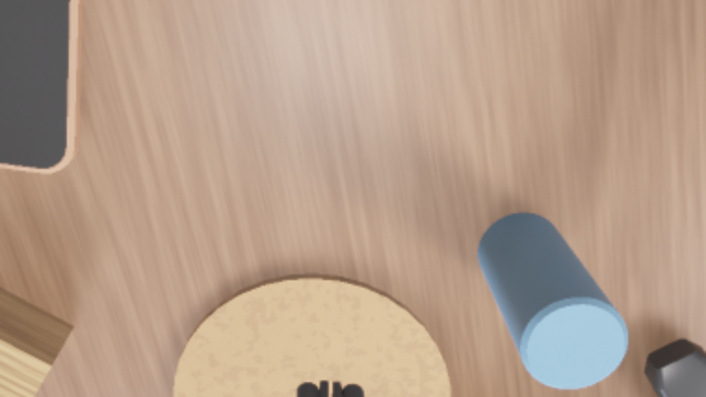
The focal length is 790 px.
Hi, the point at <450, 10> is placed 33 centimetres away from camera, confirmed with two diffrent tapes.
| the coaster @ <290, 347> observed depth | 38 centimetres |
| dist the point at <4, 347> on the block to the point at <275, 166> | 14 centimetres |
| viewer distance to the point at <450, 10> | 33 centimetres |
